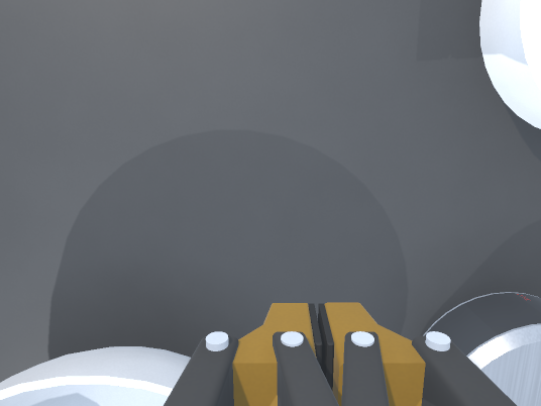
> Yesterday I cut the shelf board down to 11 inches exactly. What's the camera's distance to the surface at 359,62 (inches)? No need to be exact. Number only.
6
